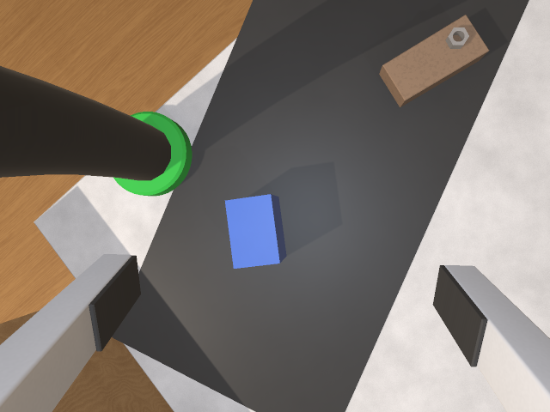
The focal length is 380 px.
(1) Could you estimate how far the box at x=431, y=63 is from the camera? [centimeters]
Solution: 35.7 centimeters, roughly.
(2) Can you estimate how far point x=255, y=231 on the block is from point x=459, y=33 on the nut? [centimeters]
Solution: They're about 26.3 centimeters apart.
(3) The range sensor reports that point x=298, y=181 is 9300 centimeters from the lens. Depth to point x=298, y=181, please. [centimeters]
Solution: That 9300 centimeters doesn't fit this picture. I'd estimate 39.7 centimeters.
